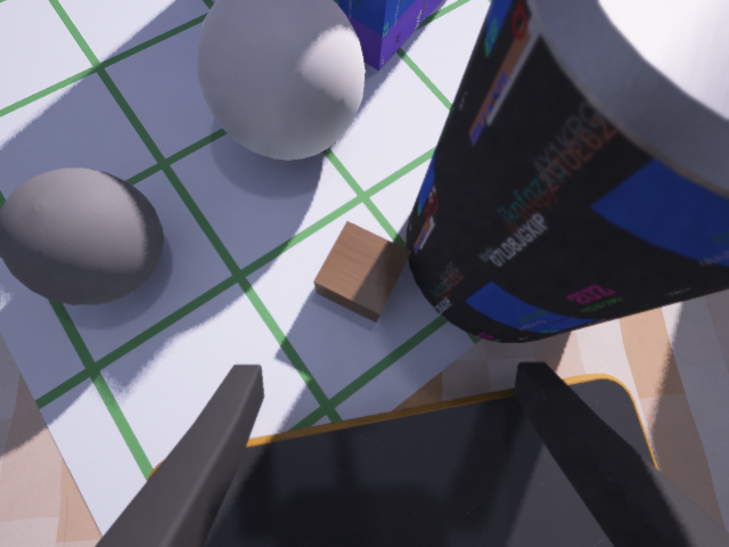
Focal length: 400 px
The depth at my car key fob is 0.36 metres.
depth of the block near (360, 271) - 0.133 metres
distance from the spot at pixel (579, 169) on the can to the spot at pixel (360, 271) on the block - 0.085 metres
